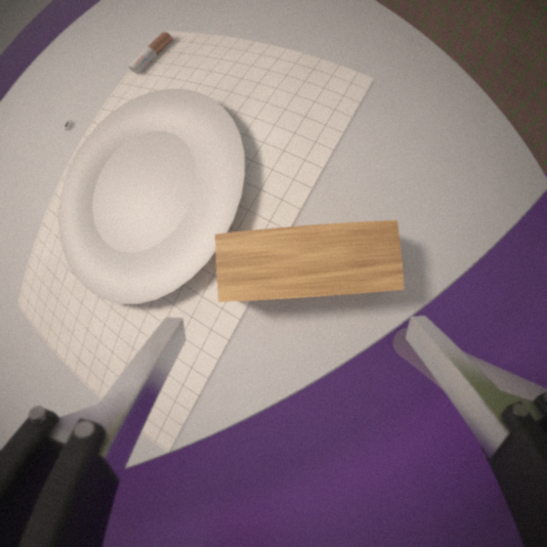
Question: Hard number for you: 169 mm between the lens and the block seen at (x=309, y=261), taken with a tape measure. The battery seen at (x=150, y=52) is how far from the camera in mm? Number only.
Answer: 223

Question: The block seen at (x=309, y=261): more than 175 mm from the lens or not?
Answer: no

